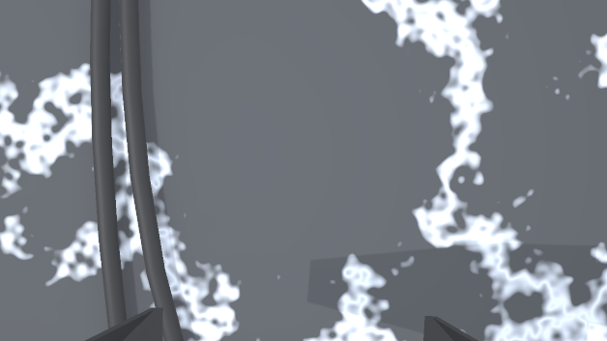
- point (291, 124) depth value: 18.5 centimetres
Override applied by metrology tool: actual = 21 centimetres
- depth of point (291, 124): 21 centimetres
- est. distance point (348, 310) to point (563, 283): 9.4 centimetres
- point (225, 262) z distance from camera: 21.2 centimetres
